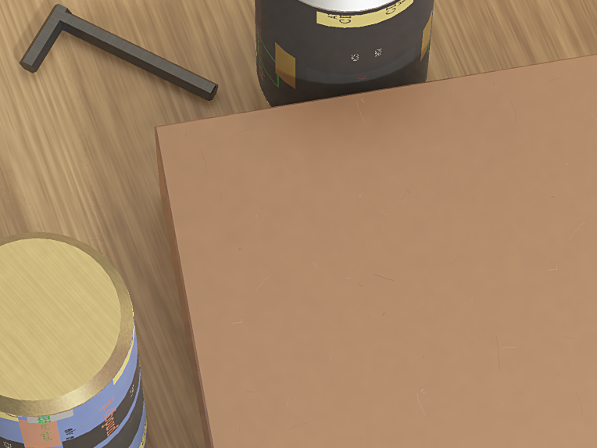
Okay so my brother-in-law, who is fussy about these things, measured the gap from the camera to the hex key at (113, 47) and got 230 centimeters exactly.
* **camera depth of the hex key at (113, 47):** 230 centimeters
